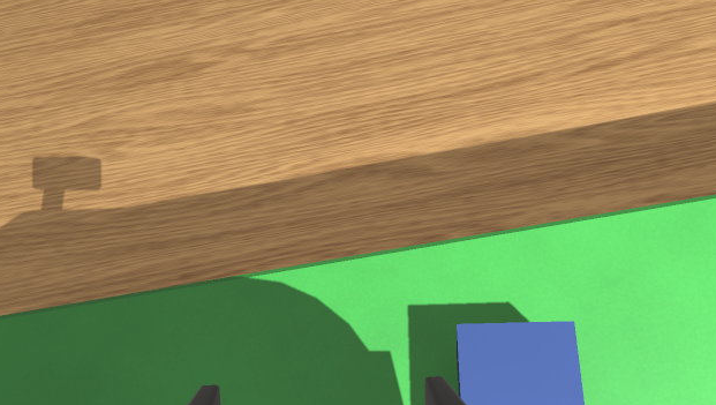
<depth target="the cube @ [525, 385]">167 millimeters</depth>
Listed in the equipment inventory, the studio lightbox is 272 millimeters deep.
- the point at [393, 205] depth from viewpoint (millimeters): 1154
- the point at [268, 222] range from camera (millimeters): 1167
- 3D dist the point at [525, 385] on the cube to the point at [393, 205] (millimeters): 988
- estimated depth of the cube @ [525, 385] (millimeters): 167
